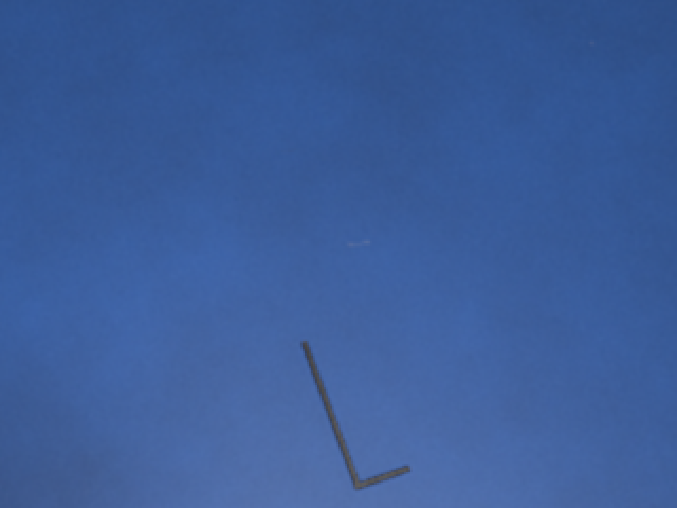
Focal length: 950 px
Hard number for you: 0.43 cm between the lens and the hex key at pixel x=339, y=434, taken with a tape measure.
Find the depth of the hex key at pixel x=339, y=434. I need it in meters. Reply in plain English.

That 0.43 cm doesn't fit this picture. I'd estimate 0.43 metres.

